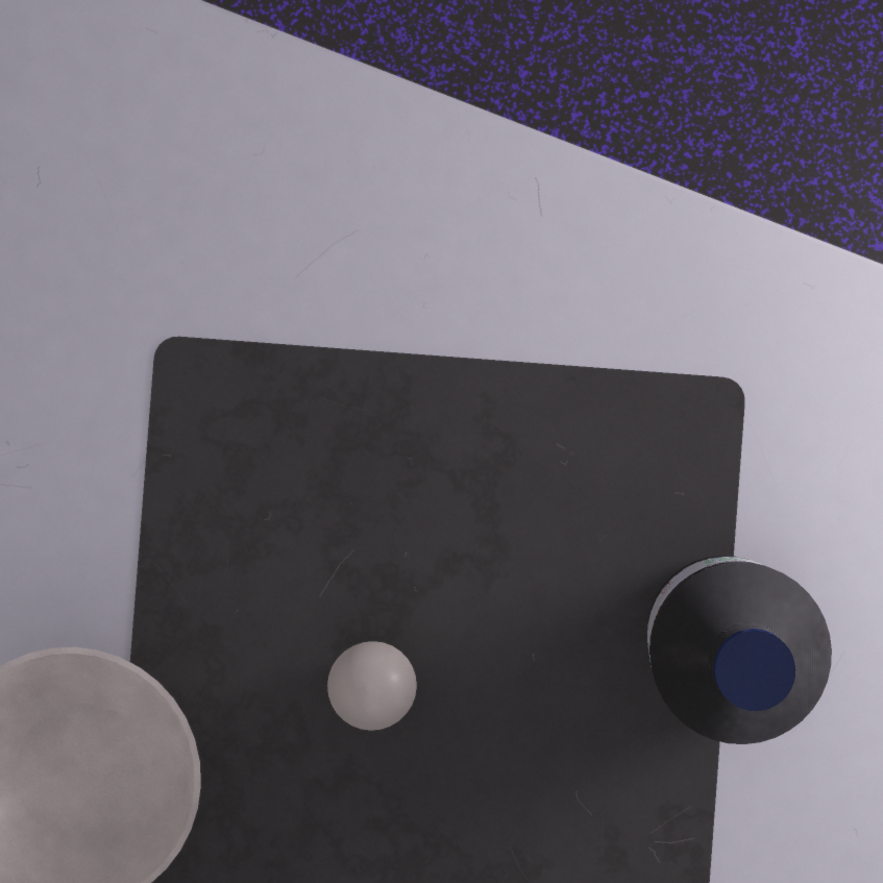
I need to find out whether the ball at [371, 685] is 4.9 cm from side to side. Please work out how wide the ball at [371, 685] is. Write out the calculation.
Depth ≈ 119.7 cm
Edges: (340, 717), (402, 655)
Size in the image = √((402 − 340)² + (717 − 655)²) = 88 px
Focal length ≈ 2500 px
Real size = depth × size in the image ÷ focal length = 119.7 × 88 ÷ 2500 = 4.2 cm
